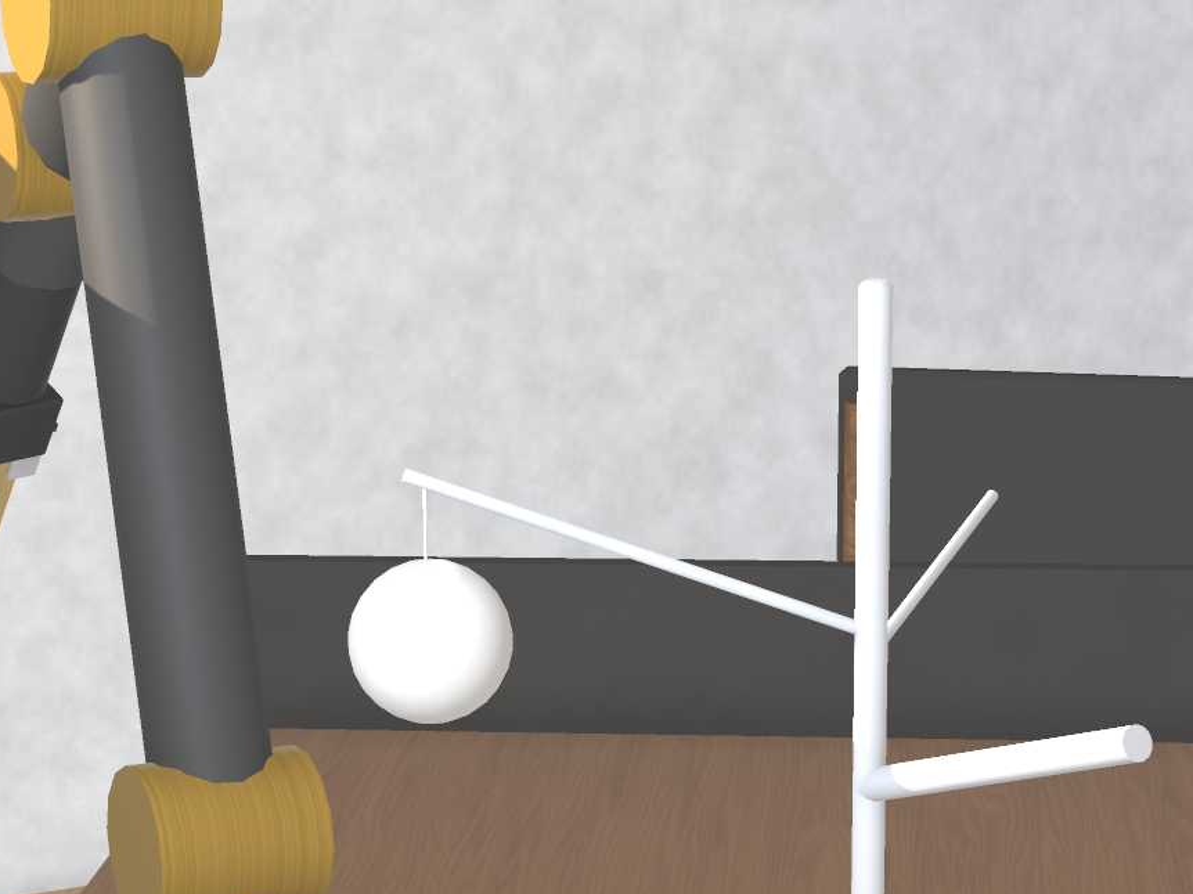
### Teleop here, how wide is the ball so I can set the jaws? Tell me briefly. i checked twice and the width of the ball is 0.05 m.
Measured across, the ball comes to 0.05 m.

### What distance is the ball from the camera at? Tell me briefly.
Measured from the camera, the ball is 1.12 m away.

